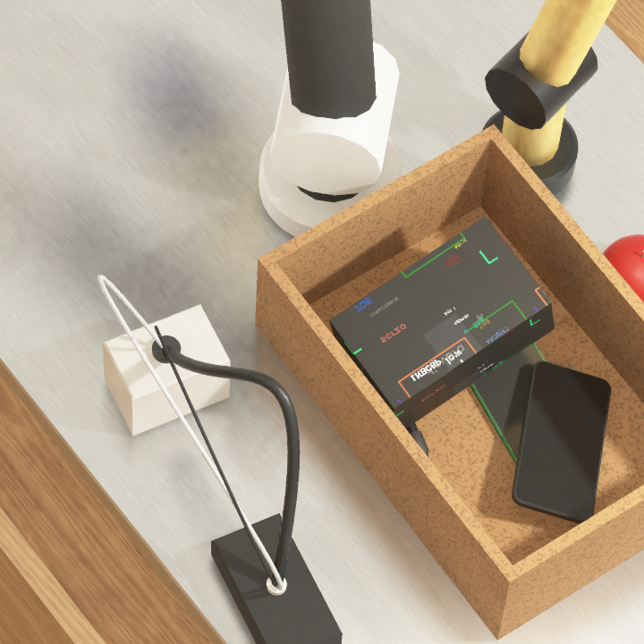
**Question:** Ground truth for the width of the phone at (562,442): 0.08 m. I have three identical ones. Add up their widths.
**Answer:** 0.24 m.

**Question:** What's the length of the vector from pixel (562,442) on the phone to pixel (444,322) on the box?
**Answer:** Around 0.16 m.

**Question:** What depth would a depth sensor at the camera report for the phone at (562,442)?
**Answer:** Around 3.04 m.

